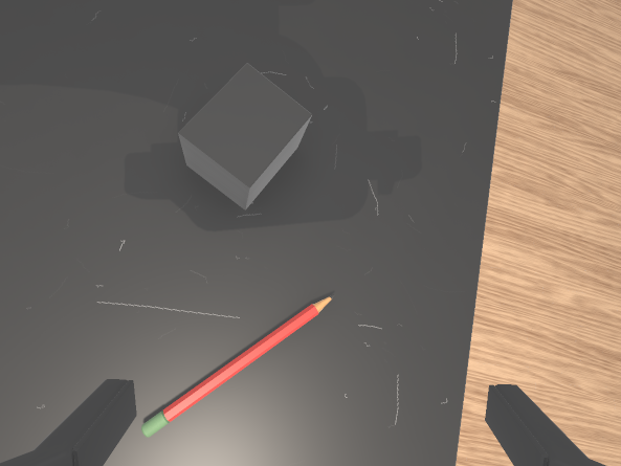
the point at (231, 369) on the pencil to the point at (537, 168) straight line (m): 1.45
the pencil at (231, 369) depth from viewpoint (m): 0.246
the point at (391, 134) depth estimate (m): 0.318
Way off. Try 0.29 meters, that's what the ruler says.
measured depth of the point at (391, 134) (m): 0.29
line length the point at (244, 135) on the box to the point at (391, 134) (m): 0.13
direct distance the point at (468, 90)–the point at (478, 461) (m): 1.043
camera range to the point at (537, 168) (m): 1.234
